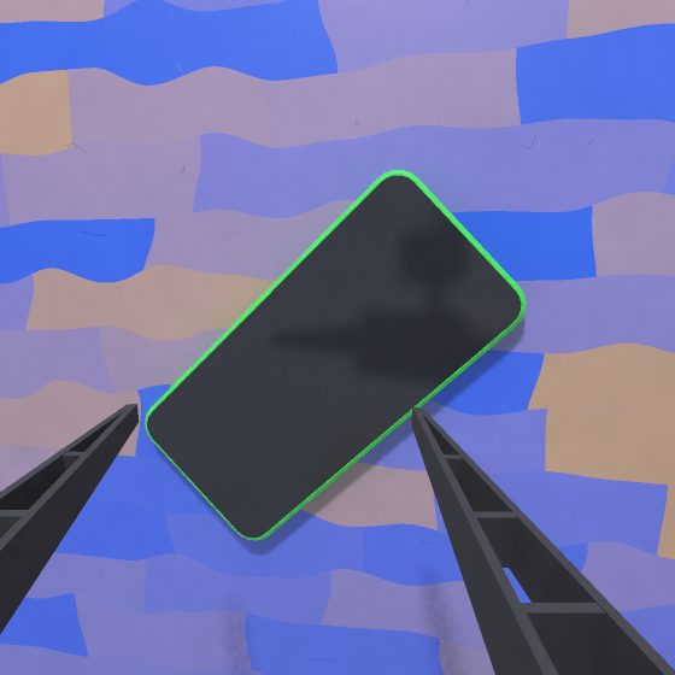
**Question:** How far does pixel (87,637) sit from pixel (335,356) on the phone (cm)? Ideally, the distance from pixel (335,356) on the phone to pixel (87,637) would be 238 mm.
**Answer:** Roughly 18.6 centimeters.

